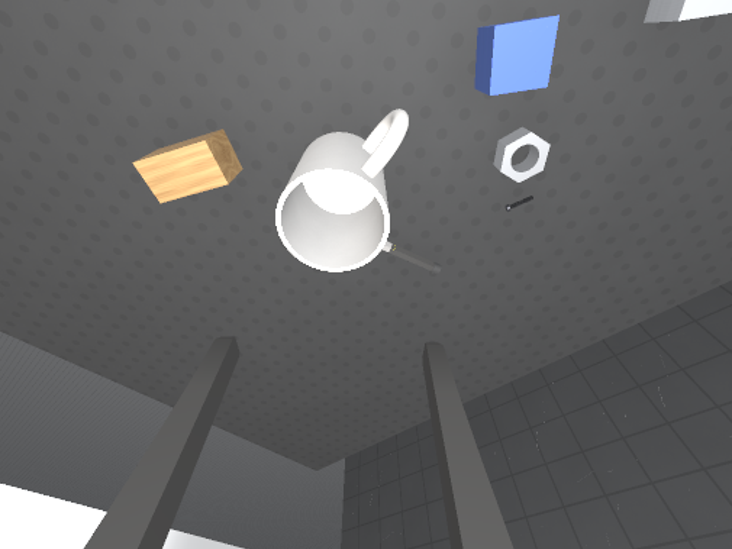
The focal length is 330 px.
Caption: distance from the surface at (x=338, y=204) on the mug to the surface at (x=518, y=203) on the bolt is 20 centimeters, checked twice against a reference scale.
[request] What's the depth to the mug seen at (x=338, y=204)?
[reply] roughly 36 centimeters
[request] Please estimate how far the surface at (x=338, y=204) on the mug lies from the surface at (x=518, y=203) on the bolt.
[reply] 20 centimeters
